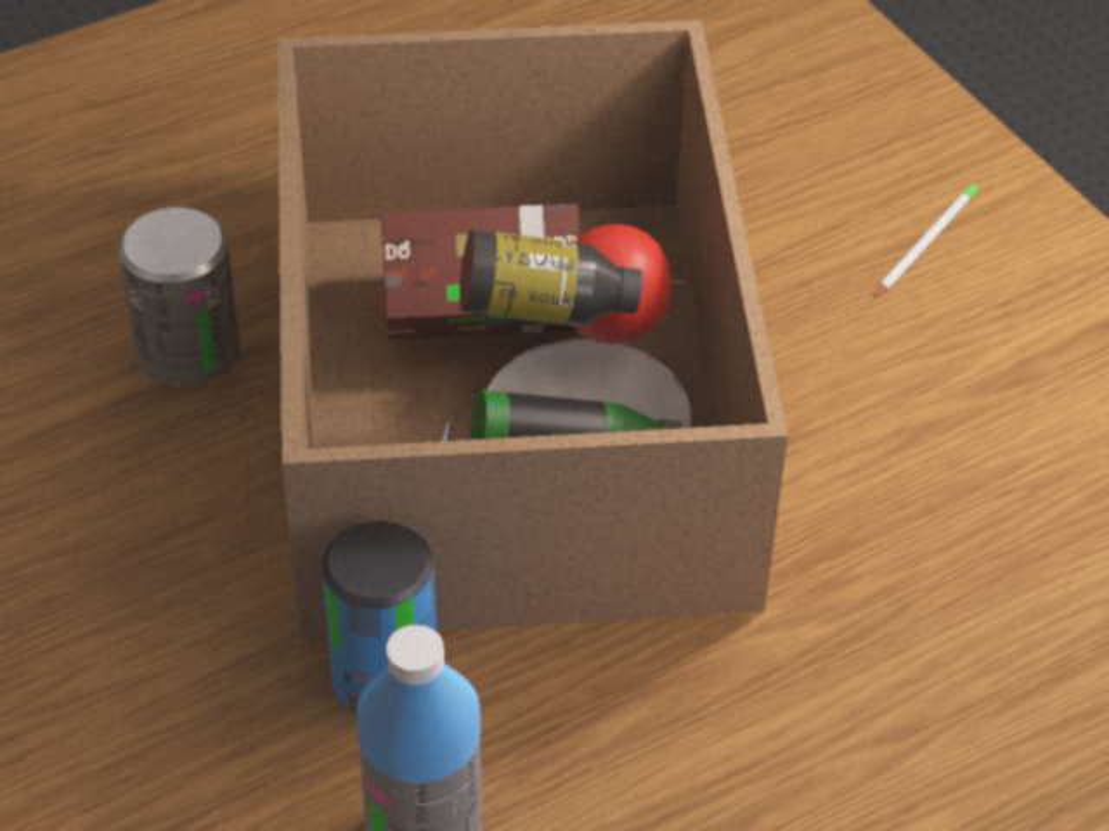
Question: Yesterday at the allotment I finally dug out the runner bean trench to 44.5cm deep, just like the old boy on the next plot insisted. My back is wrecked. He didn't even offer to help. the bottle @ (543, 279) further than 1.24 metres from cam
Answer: Yep.

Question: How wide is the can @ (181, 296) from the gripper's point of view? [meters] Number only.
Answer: 0.07

